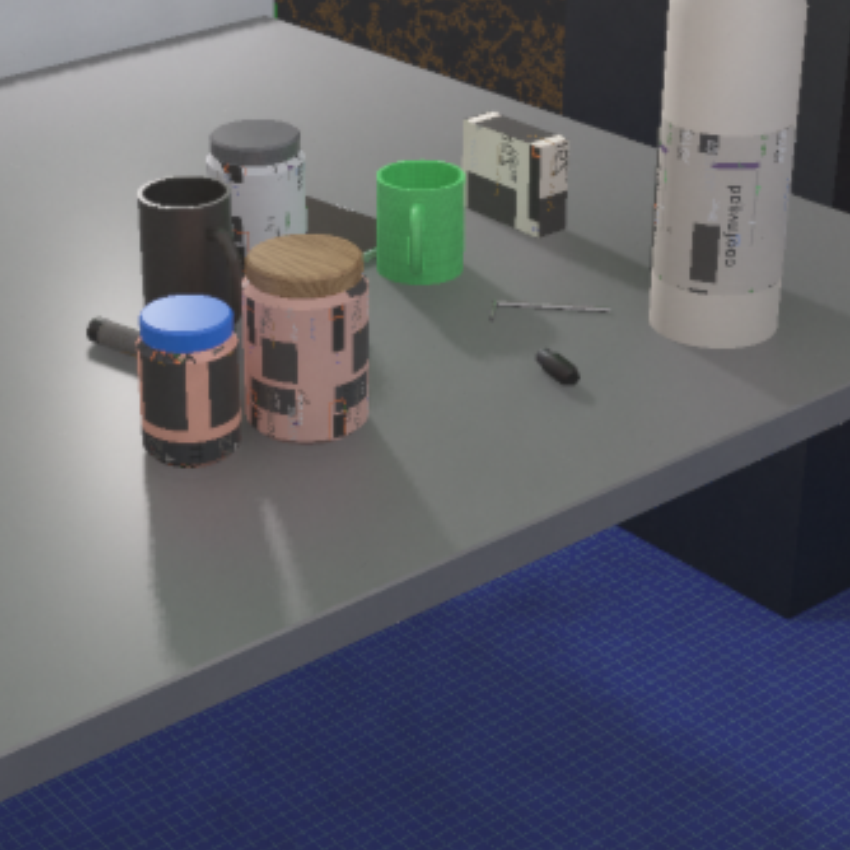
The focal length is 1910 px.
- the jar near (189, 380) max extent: 10.6 cm
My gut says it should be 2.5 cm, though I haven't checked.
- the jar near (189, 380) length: 10.6 cm
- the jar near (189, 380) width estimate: 6.1 cm
